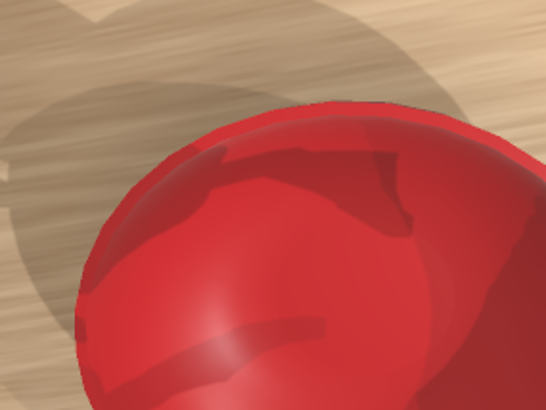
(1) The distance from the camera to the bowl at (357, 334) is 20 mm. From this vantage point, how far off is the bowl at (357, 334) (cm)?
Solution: 20 mm can't be right. It looks like about 20.5 cm.
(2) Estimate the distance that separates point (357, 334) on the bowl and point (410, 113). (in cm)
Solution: about 9.8 cm
